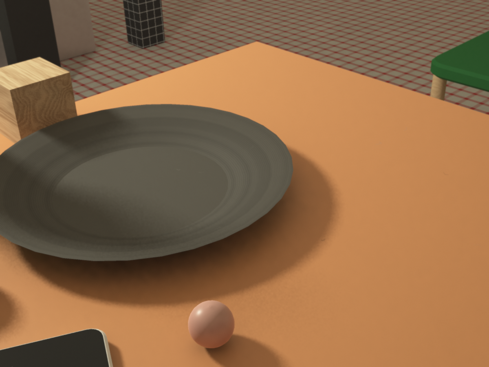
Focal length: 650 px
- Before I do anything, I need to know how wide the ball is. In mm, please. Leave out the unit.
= 25
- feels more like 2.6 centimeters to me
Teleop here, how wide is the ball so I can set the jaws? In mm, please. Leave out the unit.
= 25
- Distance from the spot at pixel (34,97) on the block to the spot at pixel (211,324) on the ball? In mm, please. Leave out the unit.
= 314
